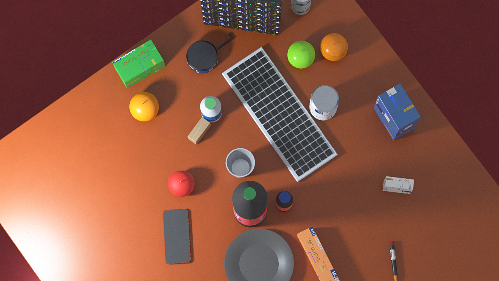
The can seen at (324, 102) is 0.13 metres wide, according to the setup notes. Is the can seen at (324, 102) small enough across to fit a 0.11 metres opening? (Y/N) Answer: N.
